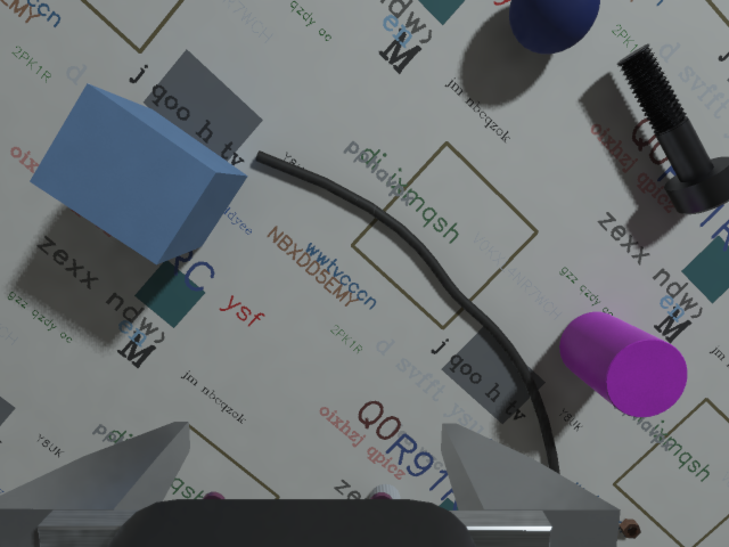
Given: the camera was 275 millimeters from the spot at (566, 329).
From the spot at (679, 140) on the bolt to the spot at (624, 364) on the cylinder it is 113 millimeters.
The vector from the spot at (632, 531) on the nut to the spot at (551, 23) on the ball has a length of 294 millimeters.
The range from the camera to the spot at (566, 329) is 275 millimeters.
